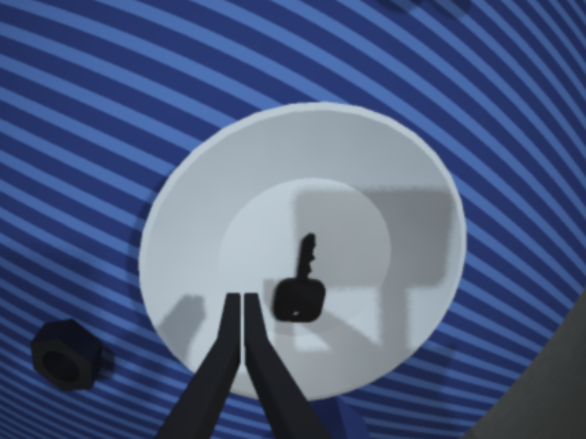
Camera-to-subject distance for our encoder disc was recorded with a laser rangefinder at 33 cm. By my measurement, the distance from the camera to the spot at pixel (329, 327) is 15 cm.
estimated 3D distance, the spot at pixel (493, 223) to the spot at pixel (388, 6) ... 10.6 cm
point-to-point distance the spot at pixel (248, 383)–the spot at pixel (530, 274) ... 15.9 cm
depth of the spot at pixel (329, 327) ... 15 cm
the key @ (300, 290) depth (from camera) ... 13.8 cm
